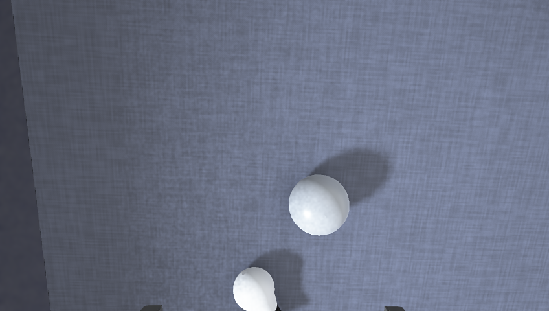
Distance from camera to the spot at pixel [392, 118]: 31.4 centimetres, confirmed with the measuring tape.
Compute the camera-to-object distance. 31.4 centimetres.
